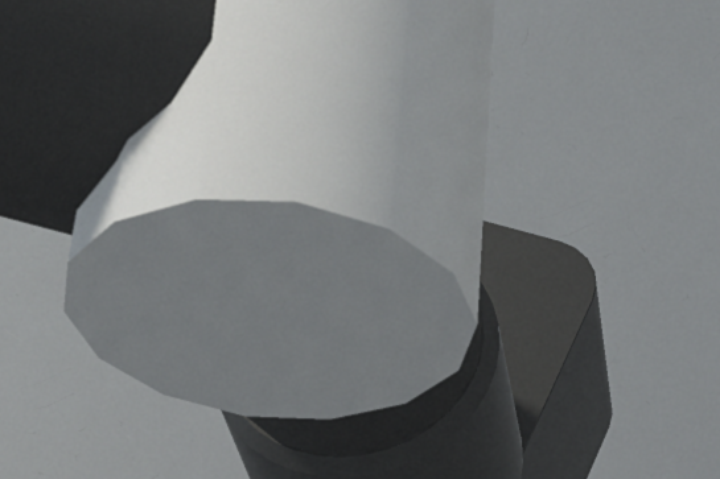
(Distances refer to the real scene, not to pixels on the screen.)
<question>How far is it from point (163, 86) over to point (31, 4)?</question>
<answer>26 millimetres</answer>
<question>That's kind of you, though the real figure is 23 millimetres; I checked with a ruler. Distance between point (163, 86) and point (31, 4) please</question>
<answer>23 millimetres</answer>
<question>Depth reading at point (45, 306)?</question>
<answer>739 millimetres</answer>
